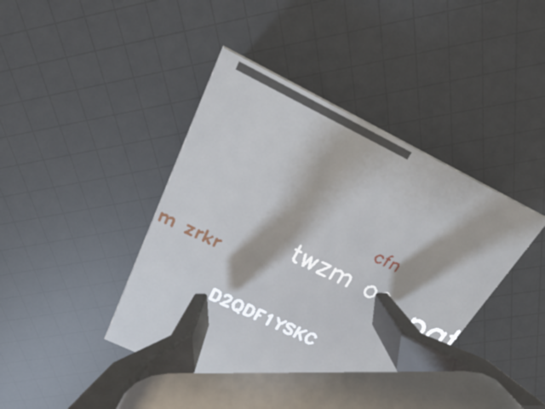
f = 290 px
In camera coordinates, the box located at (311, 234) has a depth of 4.8 inches.
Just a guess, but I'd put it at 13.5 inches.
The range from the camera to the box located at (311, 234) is 4.8 inches.
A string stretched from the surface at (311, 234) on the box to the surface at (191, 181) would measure 2.2 inches.
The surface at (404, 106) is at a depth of 5.5 inches.
